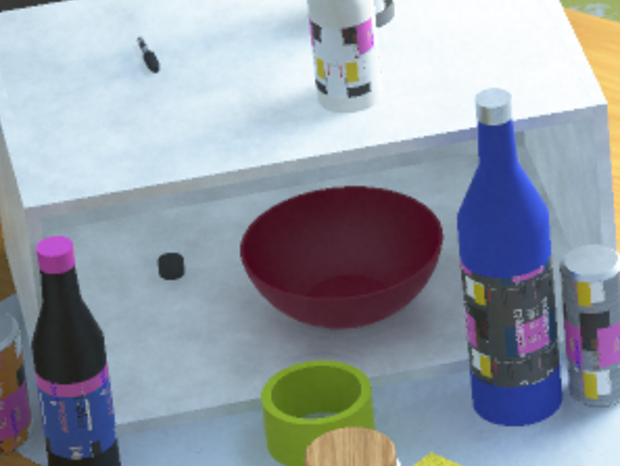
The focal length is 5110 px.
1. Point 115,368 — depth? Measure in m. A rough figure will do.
Looks like 4.4 metres.
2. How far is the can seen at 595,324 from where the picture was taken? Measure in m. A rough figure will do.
About 4.2 metres from the camera.
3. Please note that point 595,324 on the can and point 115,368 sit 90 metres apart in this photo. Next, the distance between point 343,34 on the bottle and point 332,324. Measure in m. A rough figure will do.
About 0.3 metres, straight-line.
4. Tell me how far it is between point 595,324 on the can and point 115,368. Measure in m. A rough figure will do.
90 metres can't be right. It looks like about 0.4 metres.
